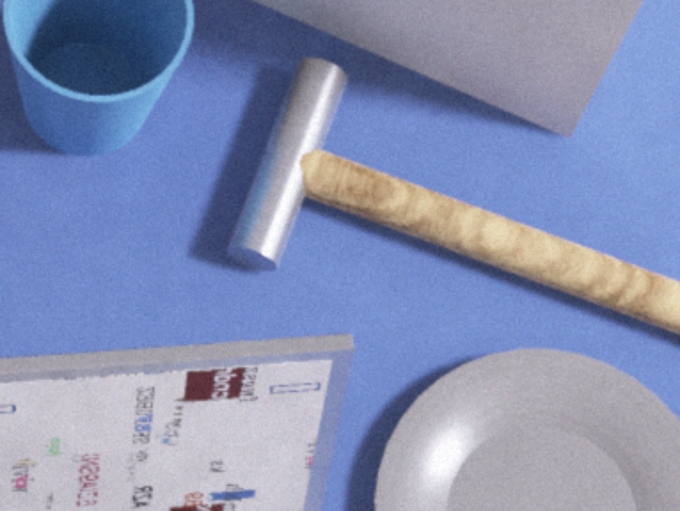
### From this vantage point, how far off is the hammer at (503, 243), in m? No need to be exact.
1.7

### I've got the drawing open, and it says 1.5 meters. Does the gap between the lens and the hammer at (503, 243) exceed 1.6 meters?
No.

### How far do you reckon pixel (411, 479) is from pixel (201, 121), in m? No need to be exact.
0.2

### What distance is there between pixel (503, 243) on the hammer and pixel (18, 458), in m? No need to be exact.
0.3

